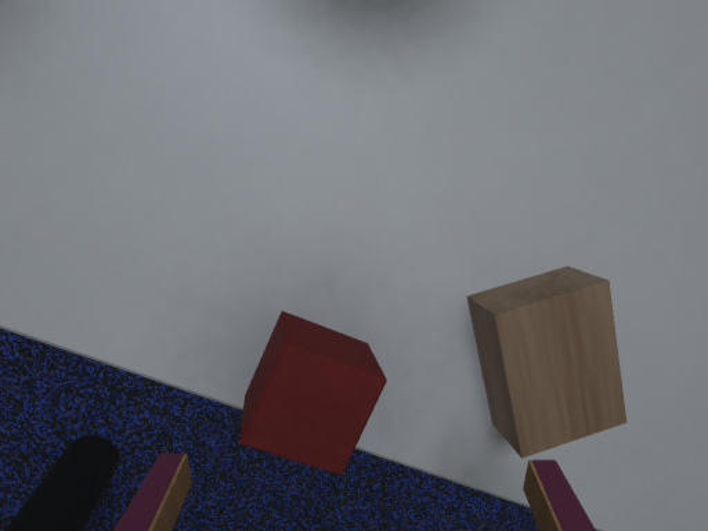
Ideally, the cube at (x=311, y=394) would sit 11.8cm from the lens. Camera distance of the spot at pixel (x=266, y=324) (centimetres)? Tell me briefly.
Somewhere near 16.9cm.

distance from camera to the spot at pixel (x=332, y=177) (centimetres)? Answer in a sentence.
The depth is 16.3cm.

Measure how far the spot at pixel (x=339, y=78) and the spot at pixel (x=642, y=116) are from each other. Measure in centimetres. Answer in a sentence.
I get 11.4cm.

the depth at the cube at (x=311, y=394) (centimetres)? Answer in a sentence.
It's about 14cm away.

